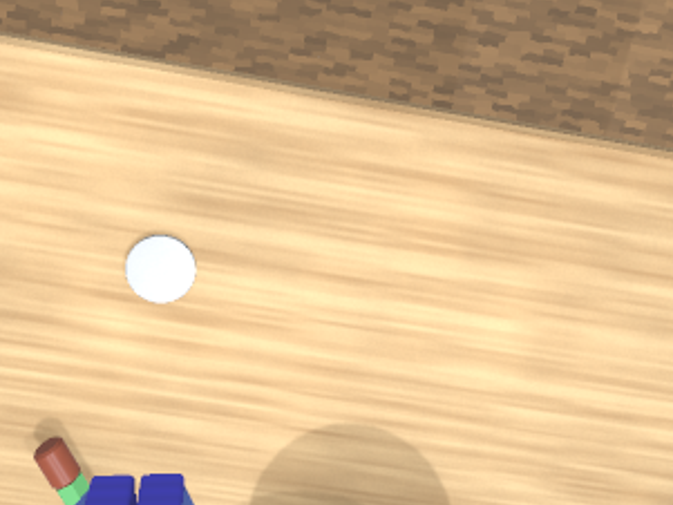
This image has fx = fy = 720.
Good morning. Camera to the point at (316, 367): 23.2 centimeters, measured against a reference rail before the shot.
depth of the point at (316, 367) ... 23.2 centimeters
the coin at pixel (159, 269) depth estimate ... 21.3 centimeters
